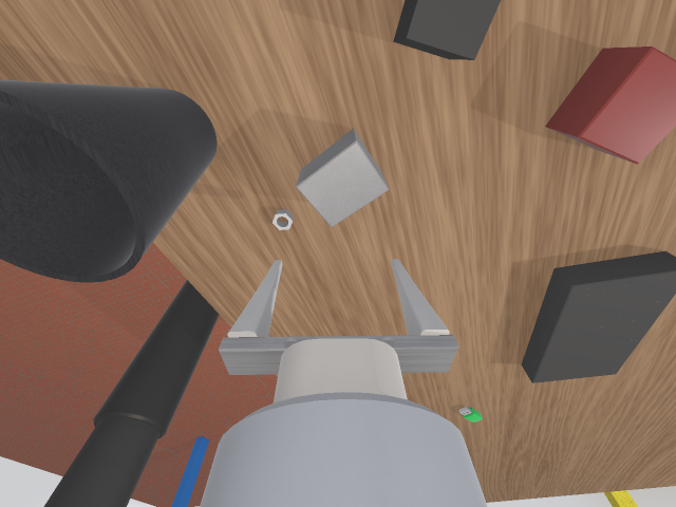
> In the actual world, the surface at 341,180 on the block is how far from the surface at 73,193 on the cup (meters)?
approx. 0.125m
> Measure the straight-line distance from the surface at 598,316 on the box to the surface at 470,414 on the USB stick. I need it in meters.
approx. 0.222m
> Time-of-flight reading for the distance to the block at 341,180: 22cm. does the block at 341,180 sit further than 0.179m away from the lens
yep
